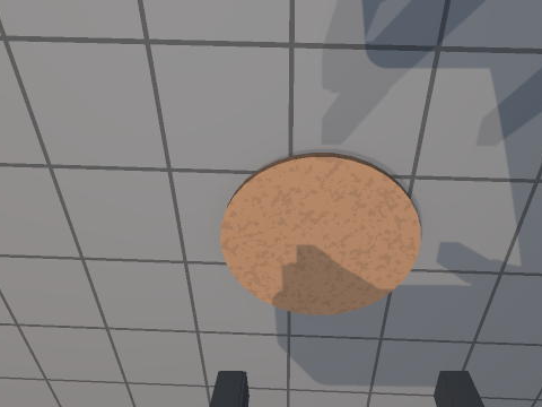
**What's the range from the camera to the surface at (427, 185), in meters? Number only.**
0.165

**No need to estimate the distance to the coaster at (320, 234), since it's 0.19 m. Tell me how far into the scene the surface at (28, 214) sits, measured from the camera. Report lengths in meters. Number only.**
0.204

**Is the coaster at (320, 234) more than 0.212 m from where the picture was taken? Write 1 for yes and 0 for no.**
0

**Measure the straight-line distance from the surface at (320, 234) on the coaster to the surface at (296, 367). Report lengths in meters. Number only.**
0.109

